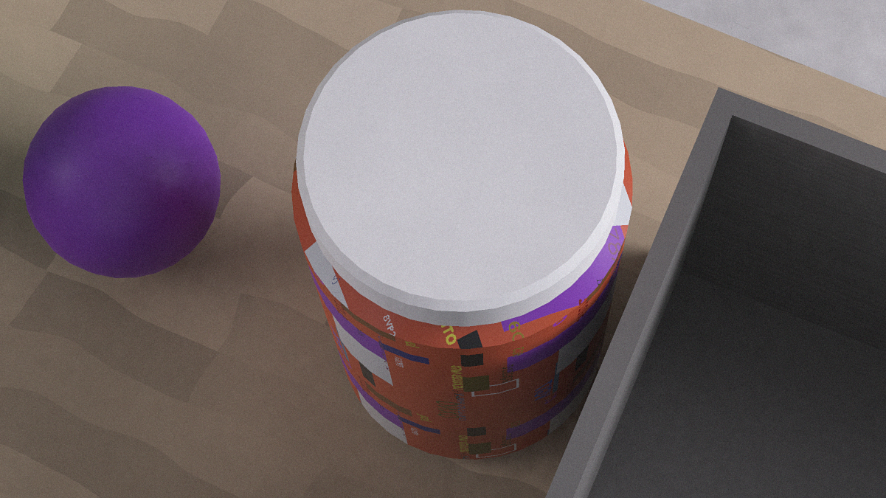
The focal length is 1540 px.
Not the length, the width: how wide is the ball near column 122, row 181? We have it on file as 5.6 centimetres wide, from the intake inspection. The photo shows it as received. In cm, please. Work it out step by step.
True span ~ 5.6 cm, as given
Answer: 5.6 cm
